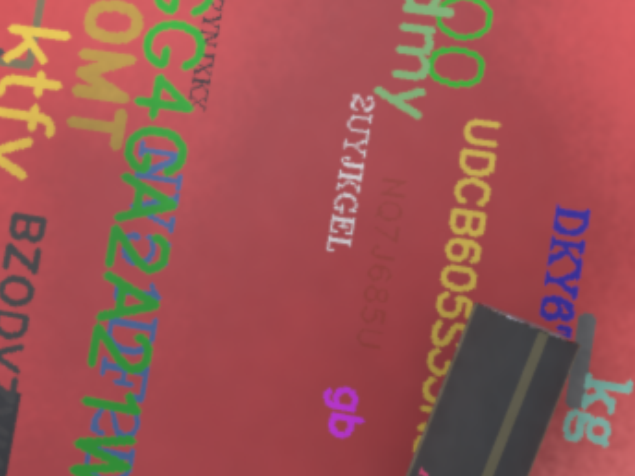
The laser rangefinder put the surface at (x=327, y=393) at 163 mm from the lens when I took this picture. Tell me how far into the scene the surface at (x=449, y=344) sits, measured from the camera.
roughly 159 mm
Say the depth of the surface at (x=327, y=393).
163 mm
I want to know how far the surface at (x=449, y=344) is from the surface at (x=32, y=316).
roughly 85 mm
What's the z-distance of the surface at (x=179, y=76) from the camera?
roughly 172 mm
